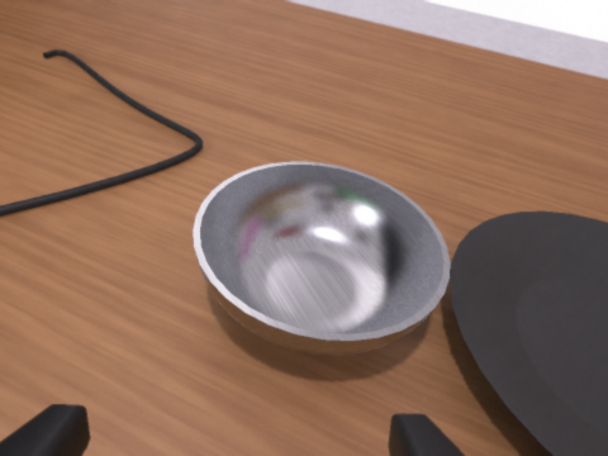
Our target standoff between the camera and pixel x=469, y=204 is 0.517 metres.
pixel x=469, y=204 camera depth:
0.314 metres.
